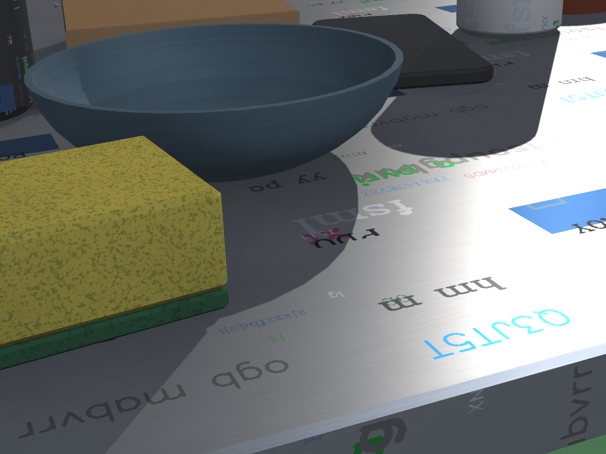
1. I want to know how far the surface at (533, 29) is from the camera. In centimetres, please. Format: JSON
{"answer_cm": 57.5}
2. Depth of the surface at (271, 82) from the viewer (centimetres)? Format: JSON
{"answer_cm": 44.1}
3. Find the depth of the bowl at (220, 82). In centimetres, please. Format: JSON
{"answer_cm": 44.4}
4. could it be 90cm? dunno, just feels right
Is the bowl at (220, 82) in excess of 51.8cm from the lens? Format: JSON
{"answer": false}
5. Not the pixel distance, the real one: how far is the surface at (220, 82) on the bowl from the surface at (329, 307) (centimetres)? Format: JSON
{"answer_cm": 20.4}
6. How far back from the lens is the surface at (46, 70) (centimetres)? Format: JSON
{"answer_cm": 38.9}
